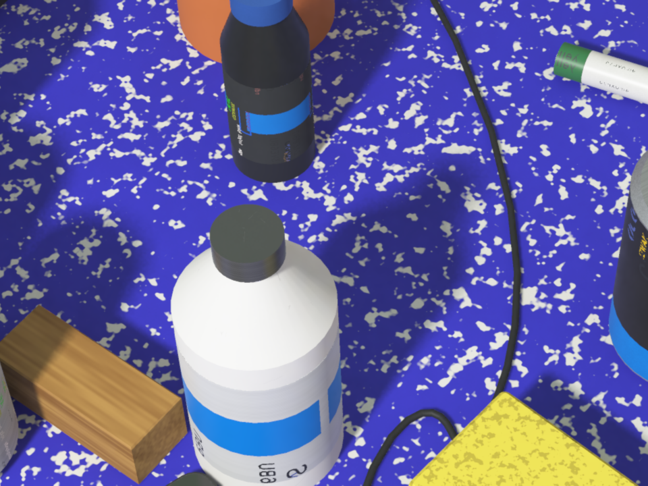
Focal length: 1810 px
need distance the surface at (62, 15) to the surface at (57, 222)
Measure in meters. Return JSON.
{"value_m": 0.15}
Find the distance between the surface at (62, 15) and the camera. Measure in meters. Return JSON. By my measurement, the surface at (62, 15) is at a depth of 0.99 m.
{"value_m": 0.99}
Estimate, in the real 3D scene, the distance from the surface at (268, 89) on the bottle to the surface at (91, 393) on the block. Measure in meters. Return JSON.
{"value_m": 0.17}
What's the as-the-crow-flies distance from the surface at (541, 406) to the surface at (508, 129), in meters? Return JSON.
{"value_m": 0.17}
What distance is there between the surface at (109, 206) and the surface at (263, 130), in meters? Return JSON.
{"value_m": 0.09}
